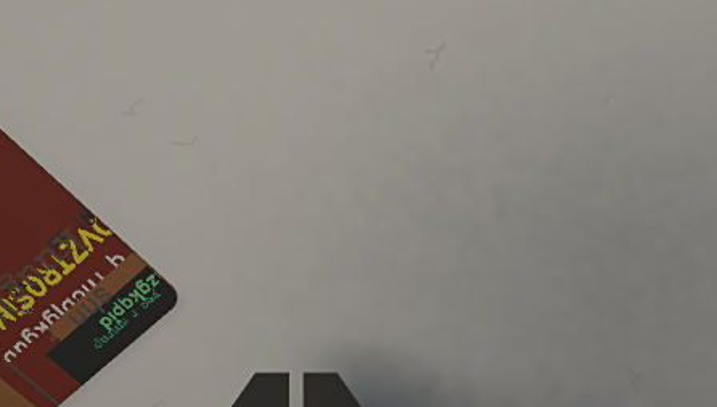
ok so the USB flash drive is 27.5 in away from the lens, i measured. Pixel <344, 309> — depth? 6.2 in
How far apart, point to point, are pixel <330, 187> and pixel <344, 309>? 1 in
